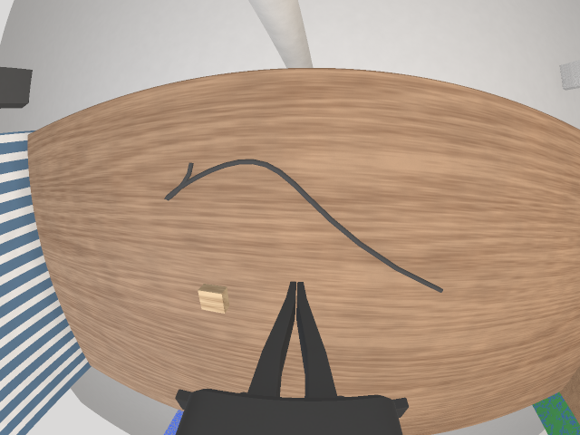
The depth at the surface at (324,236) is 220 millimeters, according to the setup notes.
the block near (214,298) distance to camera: 240 millimeters
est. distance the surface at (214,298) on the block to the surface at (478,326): 314 millimeters
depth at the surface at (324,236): 220 millimeters
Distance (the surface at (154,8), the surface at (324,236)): 1325 millimeters
